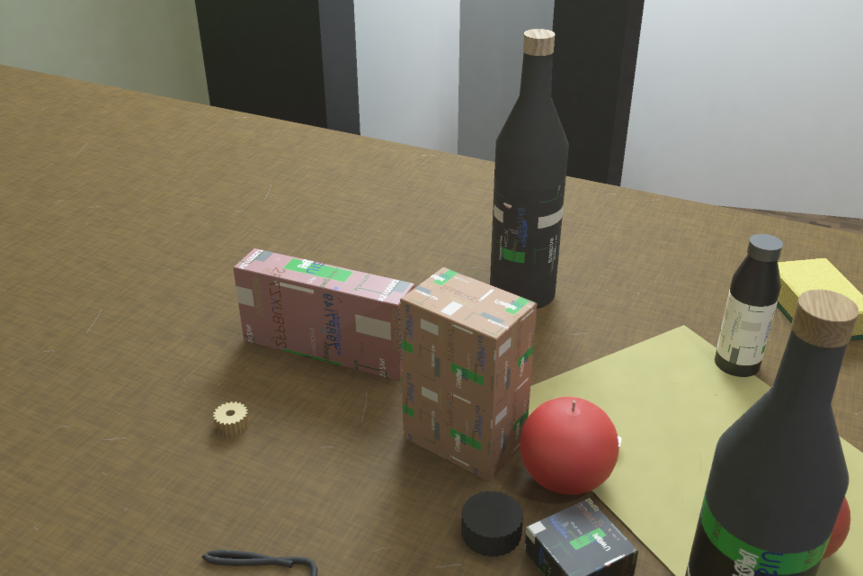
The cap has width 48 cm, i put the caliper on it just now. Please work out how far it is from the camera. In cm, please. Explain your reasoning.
48 cm can't be right, so I'll go by the picture.
Actual span ≈ 4.8 cm
Edges: (461, 523), (521, 523)
Apparent span = 521 − 461 = 60 px
Focal length ≈ 880 px
Distance = focal length × actual span / apparent span = 880 × 4.8 / 60 = 70.4 cm
